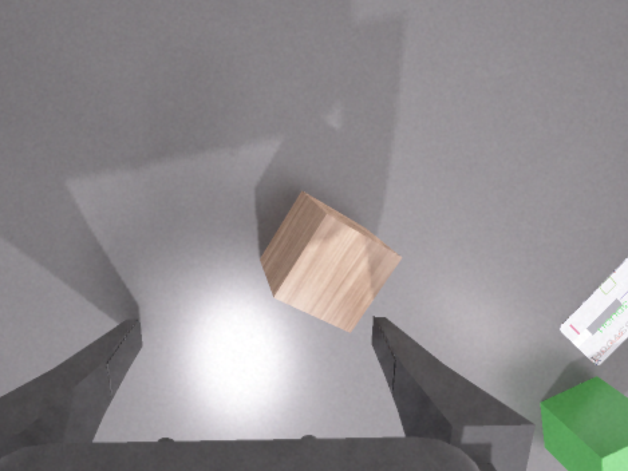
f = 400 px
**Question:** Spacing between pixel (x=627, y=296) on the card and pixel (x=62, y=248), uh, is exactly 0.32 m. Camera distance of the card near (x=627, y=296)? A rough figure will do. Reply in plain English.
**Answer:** Depth: 0.26 m.

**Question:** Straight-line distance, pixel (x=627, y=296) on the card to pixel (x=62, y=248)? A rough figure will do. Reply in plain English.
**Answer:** The stated value is 0.32 m.

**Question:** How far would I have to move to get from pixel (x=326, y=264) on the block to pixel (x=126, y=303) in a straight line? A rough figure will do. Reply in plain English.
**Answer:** I get 0.09 m.

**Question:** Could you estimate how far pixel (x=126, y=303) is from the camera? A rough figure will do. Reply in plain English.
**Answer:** That's 0.18 m.

